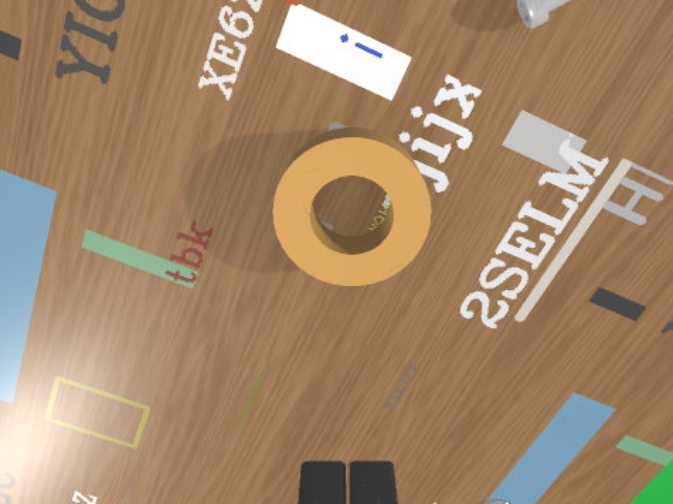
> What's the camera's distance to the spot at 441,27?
0.18 m
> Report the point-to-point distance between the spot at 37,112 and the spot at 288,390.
0.163 m
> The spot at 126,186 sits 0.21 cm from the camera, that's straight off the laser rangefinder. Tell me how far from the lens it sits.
0.21 cm can't be right. It looks like about 0.208 m.
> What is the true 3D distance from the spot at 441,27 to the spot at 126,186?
0.138 m
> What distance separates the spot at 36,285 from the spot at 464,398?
0.209 m
